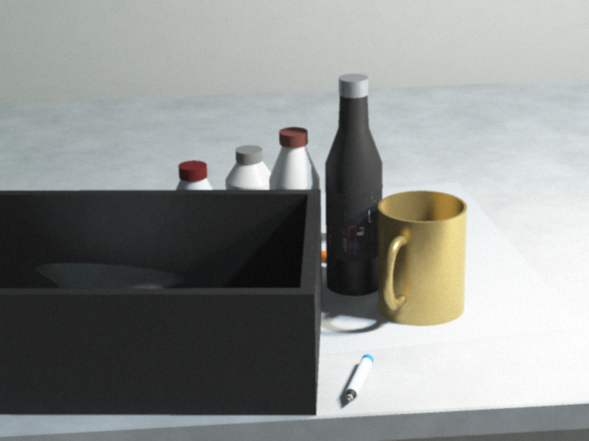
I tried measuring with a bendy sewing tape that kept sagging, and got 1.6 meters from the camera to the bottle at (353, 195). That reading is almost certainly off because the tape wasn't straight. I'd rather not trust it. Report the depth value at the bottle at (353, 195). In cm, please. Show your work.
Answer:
Physical size ≈ 23.6 cm
Edges: (353, 73), (353, 295)
Size in pixels = 295 - 73 = 222 px
Focal length ≈ 1530 px
Depth = focal length * physical size / size in pixels = 1530 * 23.6 / 222 = 162.6 cm
